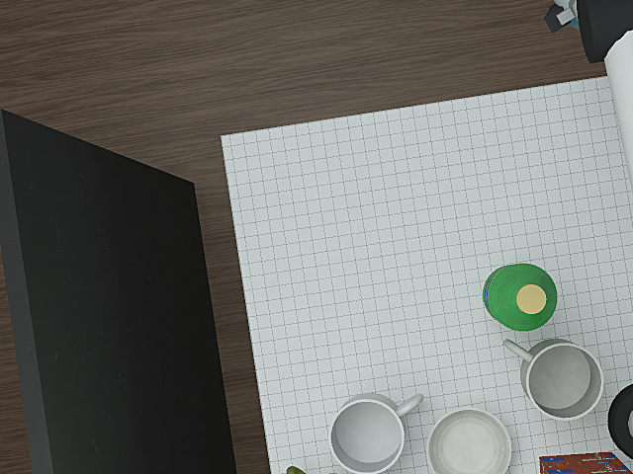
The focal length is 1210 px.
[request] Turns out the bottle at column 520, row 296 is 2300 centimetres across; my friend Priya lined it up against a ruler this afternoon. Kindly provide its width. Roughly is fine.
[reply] That 2300 centimetres doesn't fit this picture. I'd estimate 8 centimetres.
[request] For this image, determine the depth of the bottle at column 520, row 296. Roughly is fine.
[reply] 123 centimetres, roughly.
